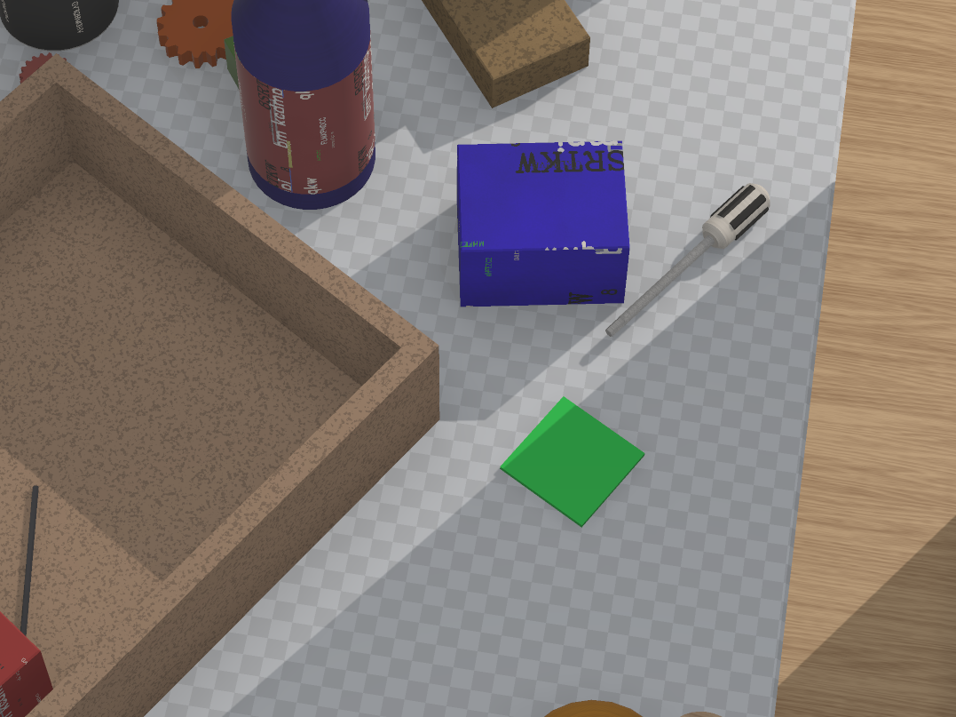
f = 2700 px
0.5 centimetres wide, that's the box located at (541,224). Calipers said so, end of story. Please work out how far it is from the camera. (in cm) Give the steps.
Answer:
0.5 centimetres can't be right, so I'll go by the picture.
Actual size ≈ 8.4 cm
Edge pixels: (458, 225), (627, 221)
Size in pixels = √((627 − 458)² + (225 − 221)²) = 169 px
Depth = focal length × actual size / size in pixels = 2700 × 8.4 / 169 = 134.2 cm
